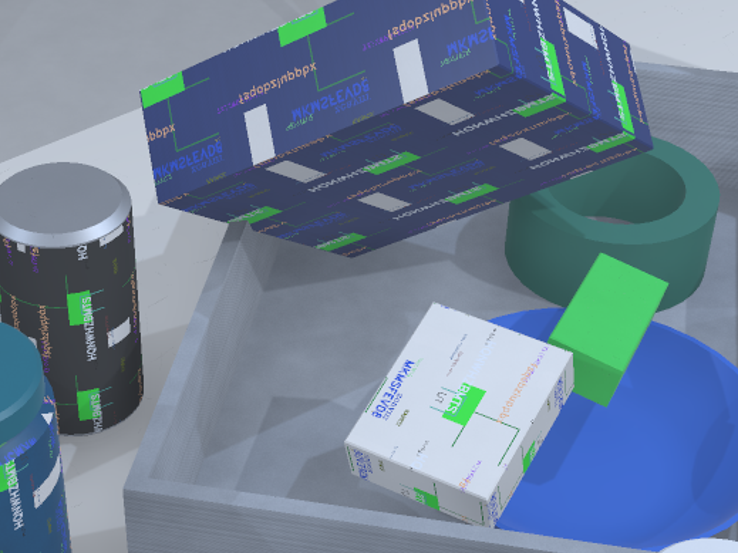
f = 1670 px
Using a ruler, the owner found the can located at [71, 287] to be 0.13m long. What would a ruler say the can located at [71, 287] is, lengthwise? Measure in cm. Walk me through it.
Physical span ≈ 13.0 cm, as given
No estimate is needed, so the answer is 13.0 cm.
